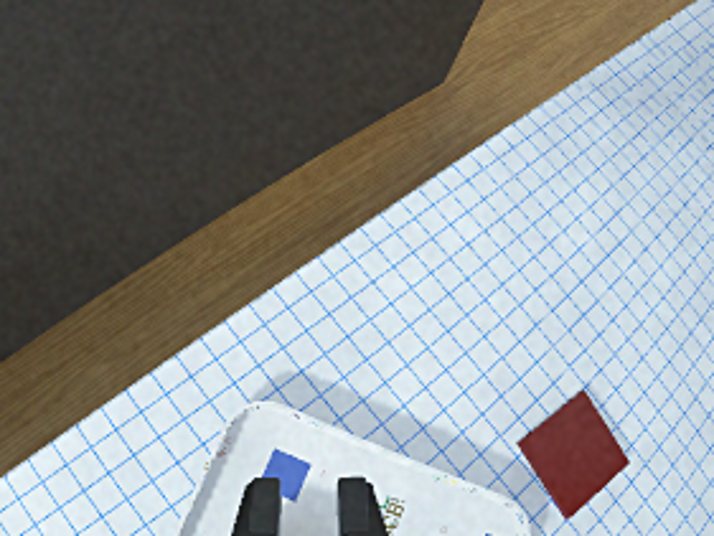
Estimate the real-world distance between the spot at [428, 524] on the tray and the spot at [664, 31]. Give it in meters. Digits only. 0.478
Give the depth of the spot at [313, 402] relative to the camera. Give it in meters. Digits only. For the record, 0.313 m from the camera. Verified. 0.313
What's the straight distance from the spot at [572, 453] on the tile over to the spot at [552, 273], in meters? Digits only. 0.111
